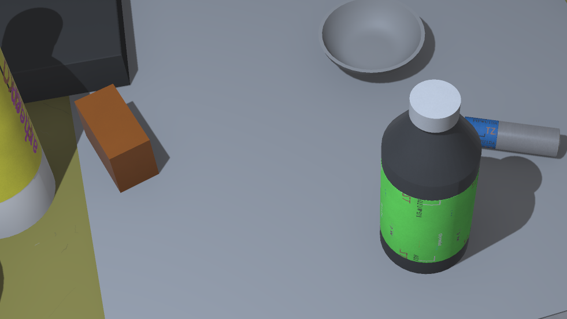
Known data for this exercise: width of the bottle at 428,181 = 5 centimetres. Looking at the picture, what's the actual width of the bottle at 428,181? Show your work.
True span = 5.0 cm, as given
Answer: 5.0 cm
